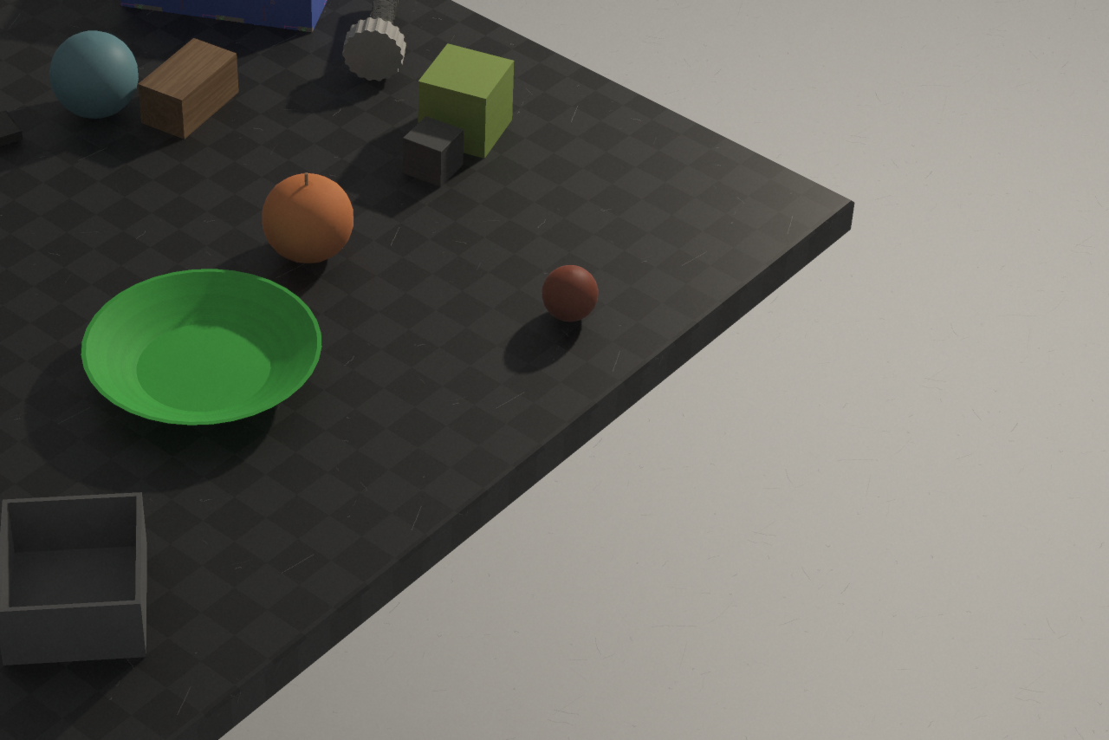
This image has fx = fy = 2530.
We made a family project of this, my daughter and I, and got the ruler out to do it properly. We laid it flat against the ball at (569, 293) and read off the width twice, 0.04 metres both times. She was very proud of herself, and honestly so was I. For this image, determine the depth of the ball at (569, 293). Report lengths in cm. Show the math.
Actual span = 4.0 cm (from the question)
Endpoints: (541, 293), (597, 293)
Span in the image = 597 − 541 = 56 px
Distance = focal length × actual span / span in the image = 2530 × 4.0 / 56 = 180.7 cm
